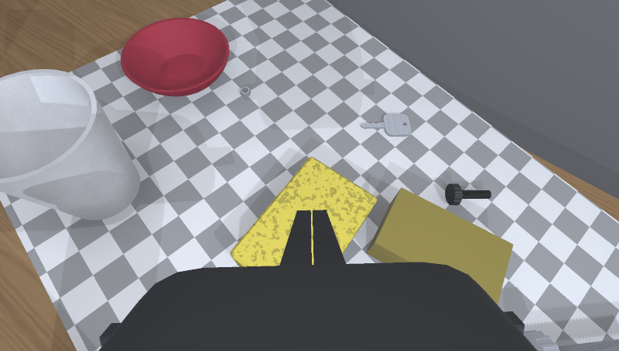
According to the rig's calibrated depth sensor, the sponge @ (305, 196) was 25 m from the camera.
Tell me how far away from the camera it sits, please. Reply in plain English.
I think there's been a mix-up: it looks like 25 cm, not 25 m.

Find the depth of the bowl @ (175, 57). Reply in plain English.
About 34.8 cm.

